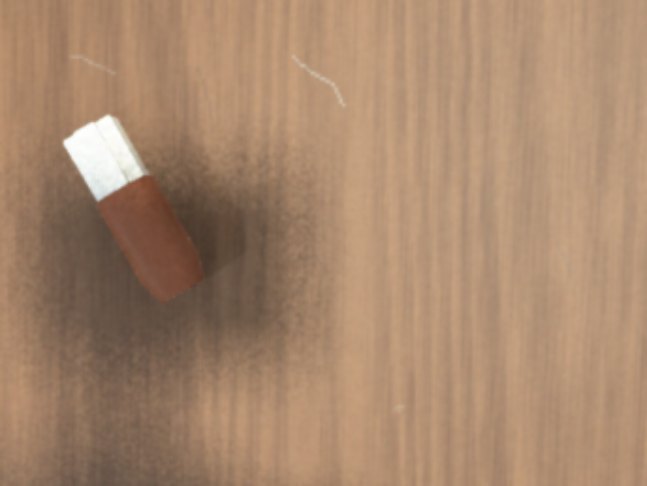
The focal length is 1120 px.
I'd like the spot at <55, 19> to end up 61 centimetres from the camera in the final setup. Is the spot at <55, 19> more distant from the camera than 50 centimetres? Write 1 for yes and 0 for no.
0

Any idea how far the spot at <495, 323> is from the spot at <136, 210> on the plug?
8.4 centimetres.

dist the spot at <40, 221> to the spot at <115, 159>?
2.6 centimetres.

